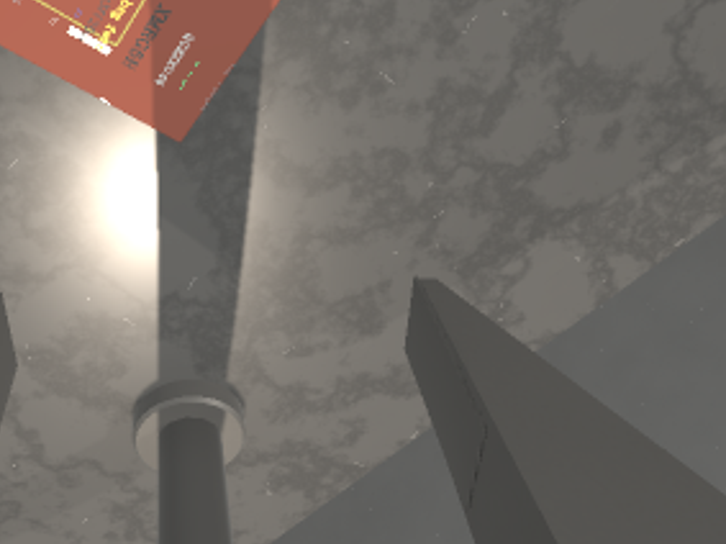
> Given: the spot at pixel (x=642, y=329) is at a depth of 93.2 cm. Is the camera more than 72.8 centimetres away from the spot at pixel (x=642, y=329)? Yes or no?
Yes
